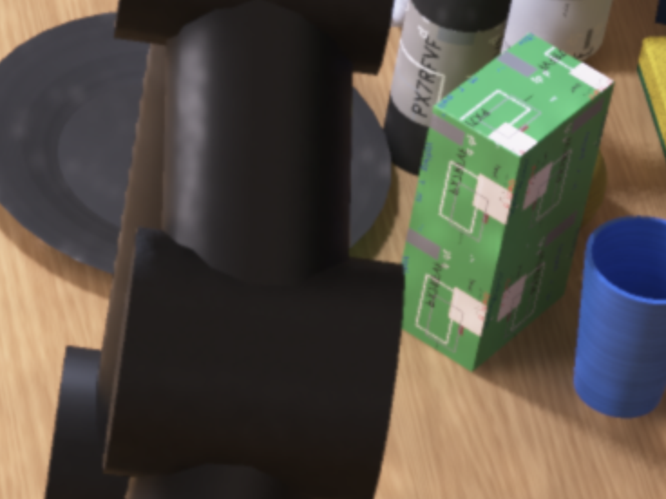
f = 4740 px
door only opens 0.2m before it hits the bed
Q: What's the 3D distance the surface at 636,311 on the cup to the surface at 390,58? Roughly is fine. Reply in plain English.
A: Around 0.3m, point to point.
